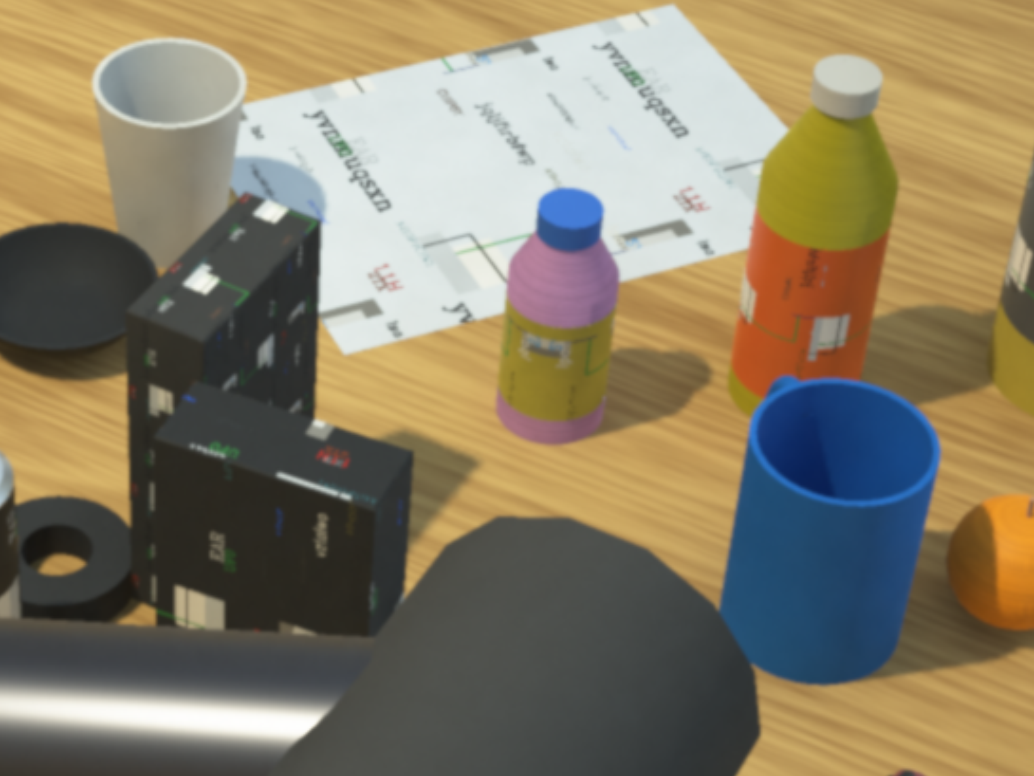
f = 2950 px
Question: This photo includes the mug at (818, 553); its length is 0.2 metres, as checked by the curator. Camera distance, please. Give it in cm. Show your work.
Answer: Actual span = 20.0 cm (your figure)
Edges: (803, 683), (855, 382)
Span in pixels = √((855 − 803)² + (683 − 382)²) = 305 px
Depth = focal length × actual span ÷ span in pixels = 2950 × 20.0 ÷ 305 = 193.4 cm
